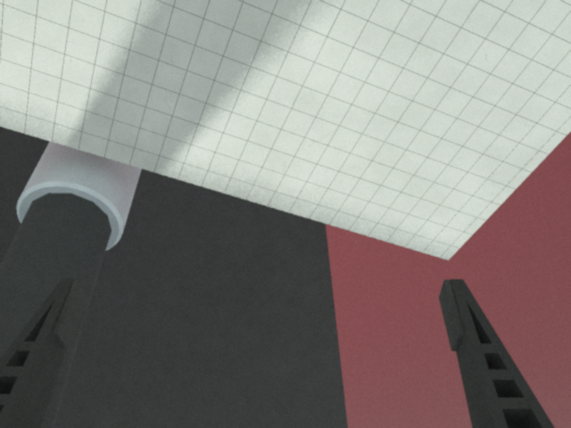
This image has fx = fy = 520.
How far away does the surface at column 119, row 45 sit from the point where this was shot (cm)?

That's 36.6 centimeters.

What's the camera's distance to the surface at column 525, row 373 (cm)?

It's about 243 centimeters away.

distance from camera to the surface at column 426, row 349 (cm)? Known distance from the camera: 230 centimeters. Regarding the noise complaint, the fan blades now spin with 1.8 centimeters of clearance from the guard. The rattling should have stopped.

Depth: 230 centimeters.

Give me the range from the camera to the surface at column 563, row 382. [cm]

The camera is 252.6 centimeters from the surface at column 563, row 382.

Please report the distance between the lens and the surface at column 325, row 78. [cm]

39.2 centimeters from the camera.

